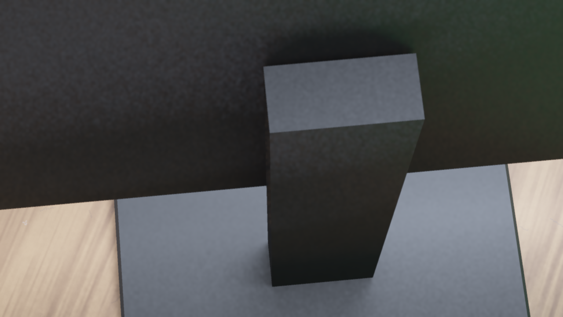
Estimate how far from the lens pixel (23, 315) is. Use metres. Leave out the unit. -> 0.745
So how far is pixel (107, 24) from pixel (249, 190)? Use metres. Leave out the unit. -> 0.321
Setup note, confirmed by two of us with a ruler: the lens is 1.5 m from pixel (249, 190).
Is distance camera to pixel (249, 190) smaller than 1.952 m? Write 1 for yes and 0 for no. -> 1
